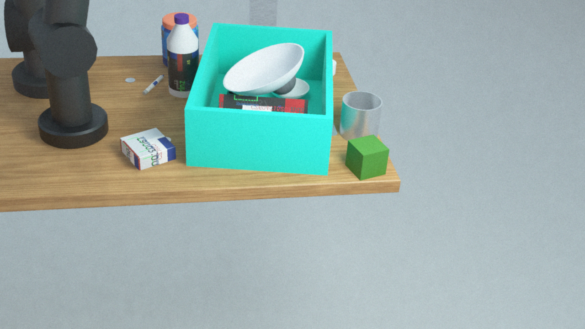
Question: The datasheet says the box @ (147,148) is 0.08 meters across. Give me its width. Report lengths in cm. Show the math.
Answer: Actual size ~ 8.0 cm, as given
So the width is 8.0 cm.
